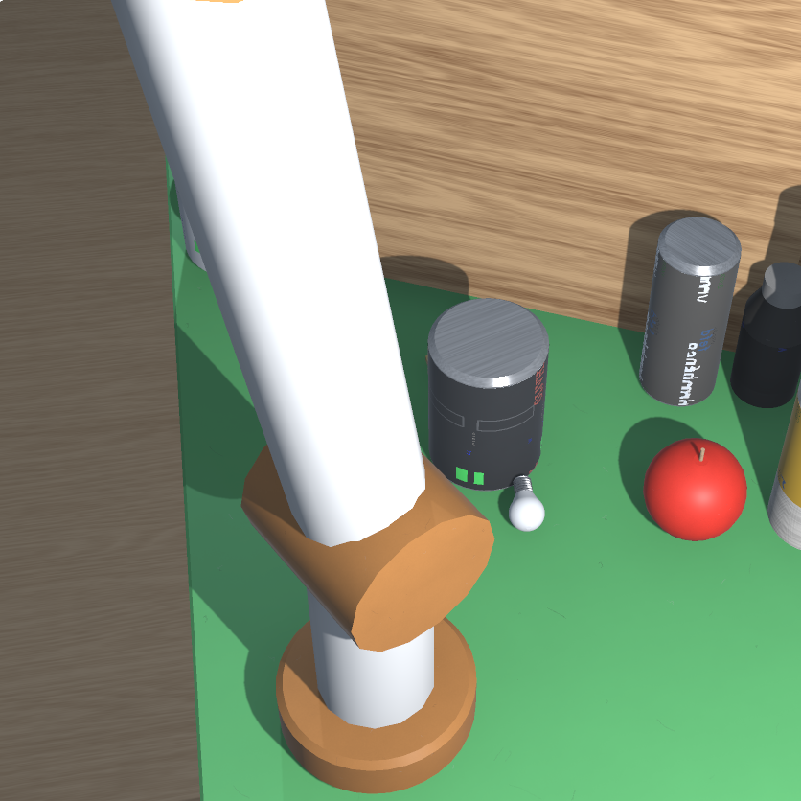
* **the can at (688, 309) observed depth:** 39.3 in.
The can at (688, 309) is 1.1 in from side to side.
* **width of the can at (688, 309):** 1.1 in.
